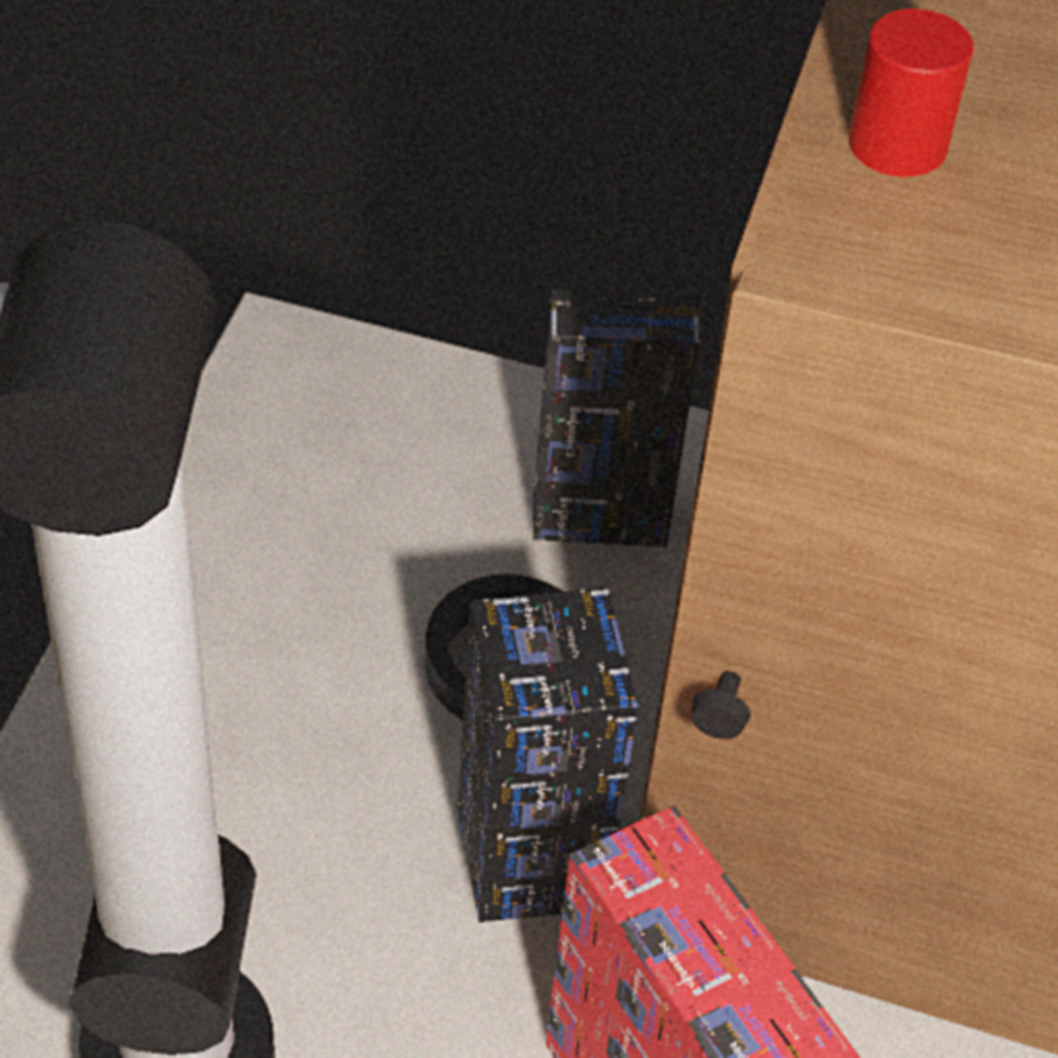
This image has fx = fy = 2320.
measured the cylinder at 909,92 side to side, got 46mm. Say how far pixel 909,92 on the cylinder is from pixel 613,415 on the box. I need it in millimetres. 544mm
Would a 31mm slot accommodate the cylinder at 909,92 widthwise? No
